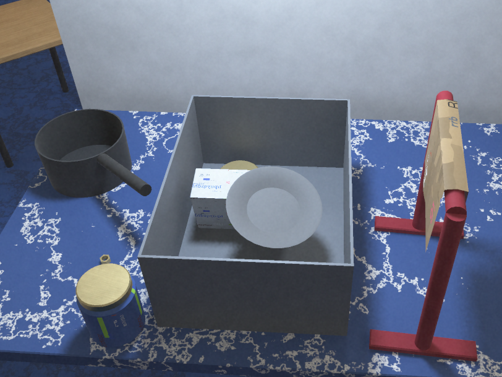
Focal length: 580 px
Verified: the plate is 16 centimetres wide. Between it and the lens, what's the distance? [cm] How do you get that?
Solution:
Physical size: about 16.0 cm (given)
Edge pixels: (226, 207), (321, 207)
Size in the image = 321 - 226 = 95 px
Distance = focal length * physical size / size in the image = 580 * 16.0 / 95 = 97.7 cm
